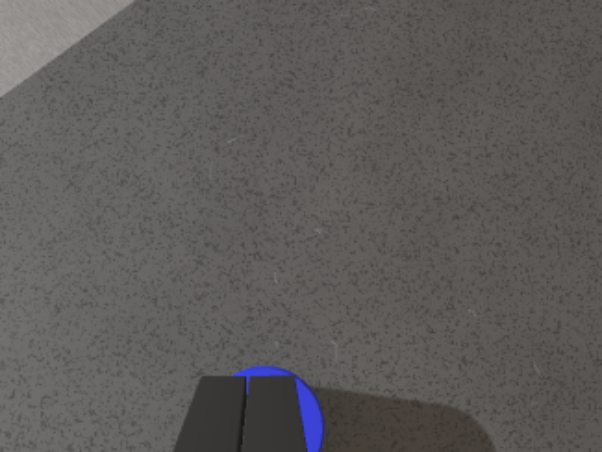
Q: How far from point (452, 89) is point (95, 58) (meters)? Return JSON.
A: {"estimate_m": 0.195}
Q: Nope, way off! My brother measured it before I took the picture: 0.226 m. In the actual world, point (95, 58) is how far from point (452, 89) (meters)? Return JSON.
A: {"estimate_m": 0.226}
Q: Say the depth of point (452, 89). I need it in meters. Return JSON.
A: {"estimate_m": 0.496}
